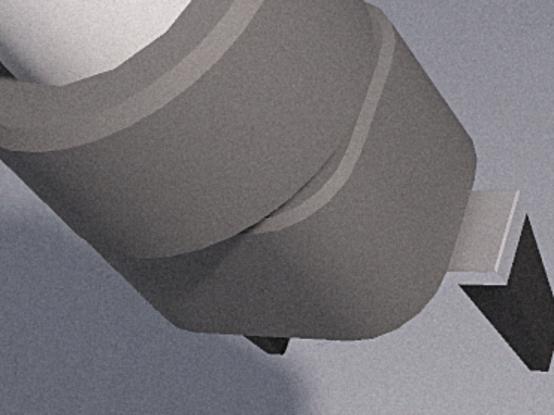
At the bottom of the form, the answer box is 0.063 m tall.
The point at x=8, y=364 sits 0.76 m from the camera.
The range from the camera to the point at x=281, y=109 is 0.3 m.
